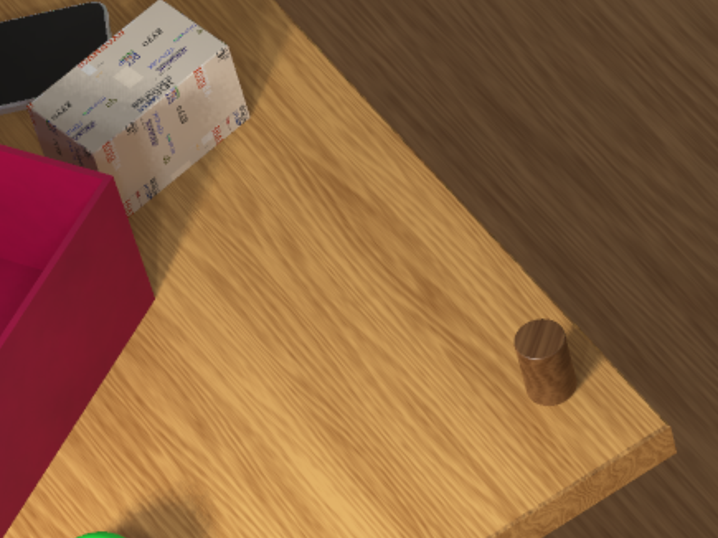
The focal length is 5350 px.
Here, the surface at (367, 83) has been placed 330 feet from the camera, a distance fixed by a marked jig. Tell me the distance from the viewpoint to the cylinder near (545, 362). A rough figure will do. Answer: About 11 feet.
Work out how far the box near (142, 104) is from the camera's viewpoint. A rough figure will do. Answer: About 11 feet.
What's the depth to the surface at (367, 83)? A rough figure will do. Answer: I think there's been a mix-up: it looks like 14 feet, not 330 feet.
